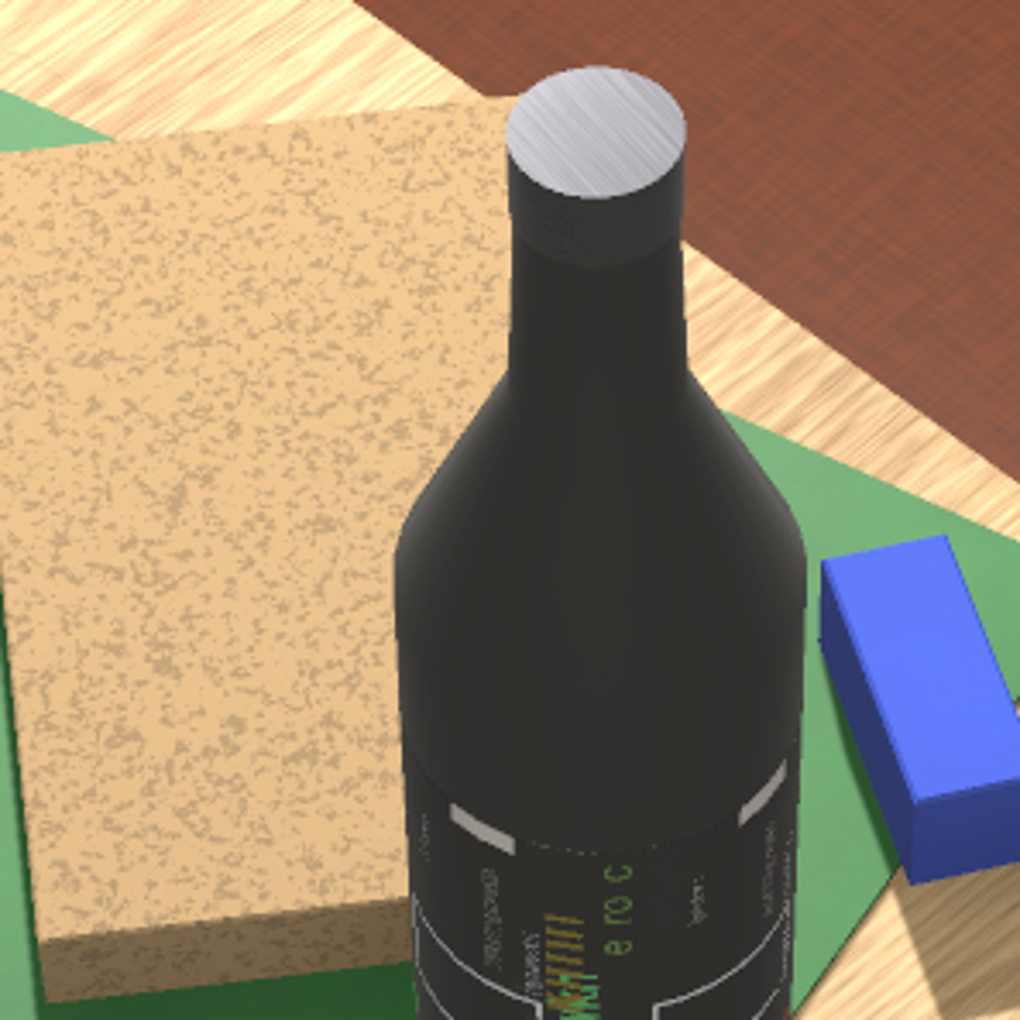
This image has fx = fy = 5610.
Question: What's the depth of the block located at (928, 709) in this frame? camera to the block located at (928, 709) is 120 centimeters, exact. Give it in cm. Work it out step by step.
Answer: Depth ≈ 120.0 cm (your figure)
No estimate is needed, so the answer is 120.0 cm.
